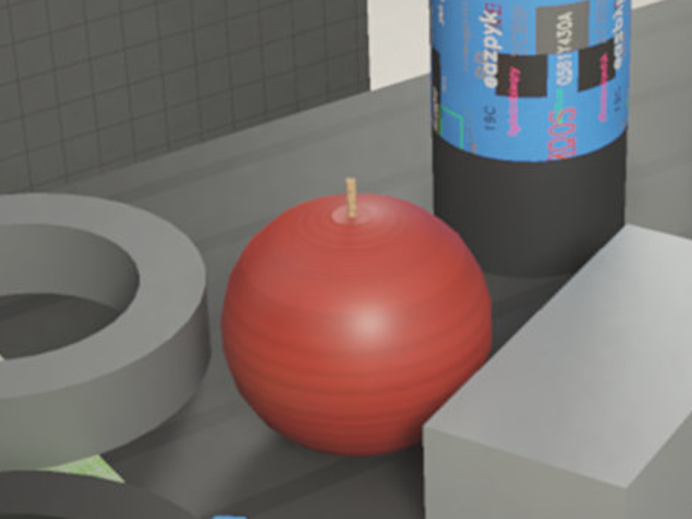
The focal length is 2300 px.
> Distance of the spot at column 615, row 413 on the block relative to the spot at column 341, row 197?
Roughly 4 inches in a straight line.
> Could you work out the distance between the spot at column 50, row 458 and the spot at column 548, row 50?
They're about 7 inches apart.
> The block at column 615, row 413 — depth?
I'd estimate 22 inches.
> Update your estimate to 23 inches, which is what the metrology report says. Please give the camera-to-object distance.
It's 23 inches away.
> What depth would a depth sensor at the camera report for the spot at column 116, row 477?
The camera is 25 inches from the spot at column 116, row 477.
